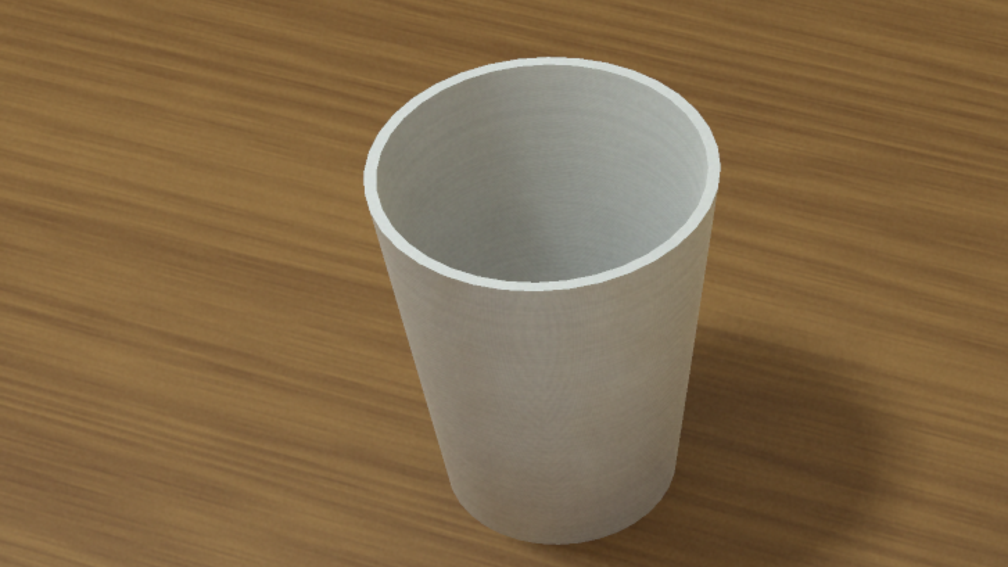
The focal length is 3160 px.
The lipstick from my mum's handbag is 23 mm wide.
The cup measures 78 mm across.
